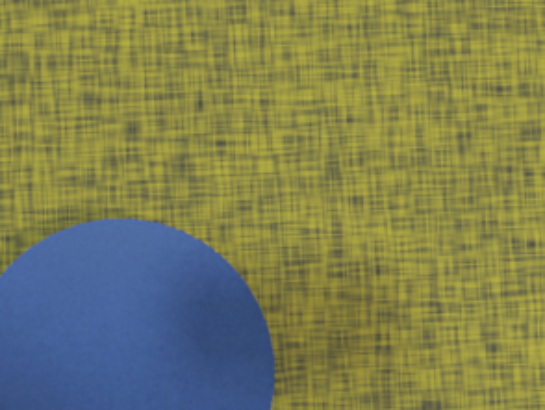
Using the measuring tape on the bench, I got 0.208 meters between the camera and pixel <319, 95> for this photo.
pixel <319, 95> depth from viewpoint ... 0.208 meters
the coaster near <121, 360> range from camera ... 0.198 meters
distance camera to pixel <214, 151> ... 0.204 meters
